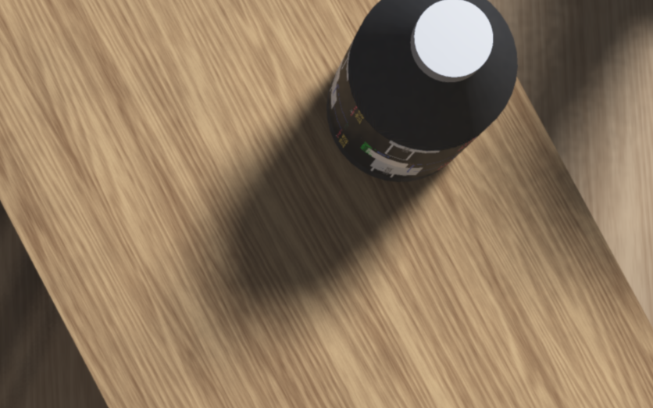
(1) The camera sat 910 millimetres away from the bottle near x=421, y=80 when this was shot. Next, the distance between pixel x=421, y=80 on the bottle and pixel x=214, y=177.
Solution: 176 millimetres
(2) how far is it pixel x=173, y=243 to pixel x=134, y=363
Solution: 55 millimetres
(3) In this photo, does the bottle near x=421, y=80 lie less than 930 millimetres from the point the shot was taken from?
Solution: Yes
